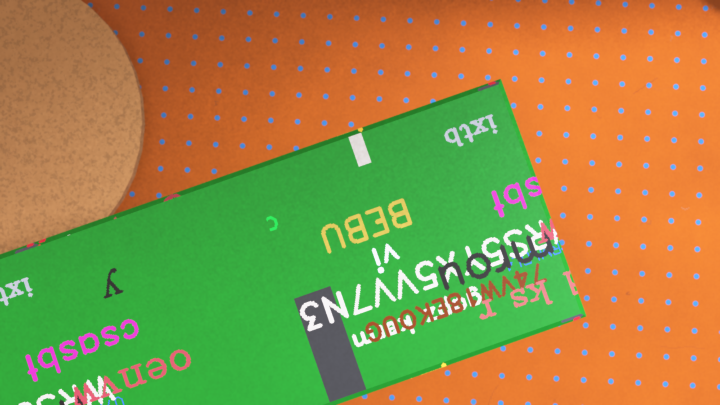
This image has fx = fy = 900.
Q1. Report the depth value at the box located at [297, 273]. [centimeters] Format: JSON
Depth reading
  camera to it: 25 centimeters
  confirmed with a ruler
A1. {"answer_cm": 25}

